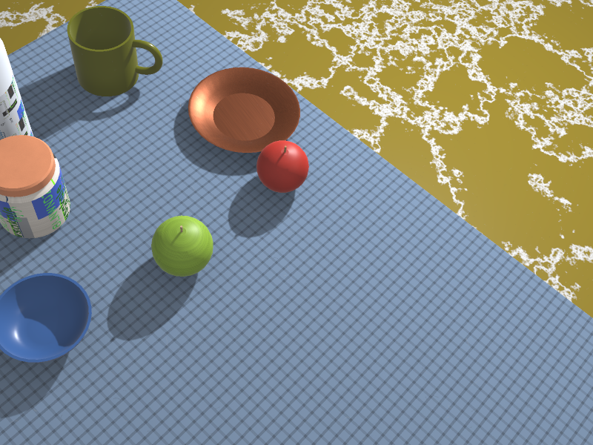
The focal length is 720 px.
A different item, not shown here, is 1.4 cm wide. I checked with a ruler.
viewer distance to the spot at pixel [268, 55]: 202.8 cm
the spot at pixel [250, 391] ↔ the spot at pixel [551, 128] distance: 151.2 cm
